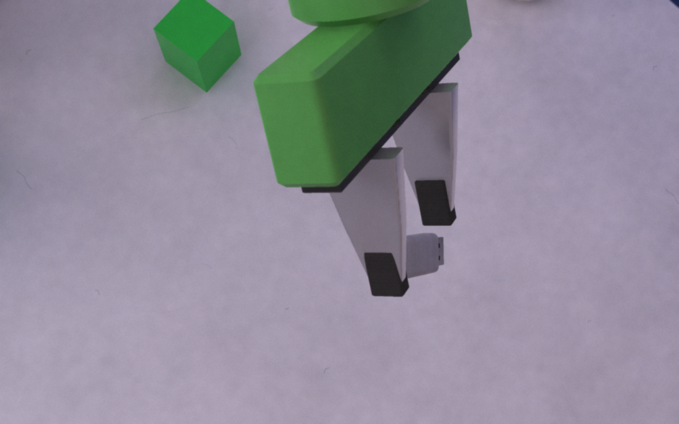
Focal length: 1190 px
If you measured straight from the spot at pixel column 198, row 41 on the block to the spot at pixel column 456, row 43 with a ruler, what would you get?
31.7 cm

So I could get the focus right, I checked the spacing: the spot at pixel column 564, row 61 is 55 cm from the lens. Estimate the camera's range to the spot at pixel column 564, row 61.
The answer is 55 cm.

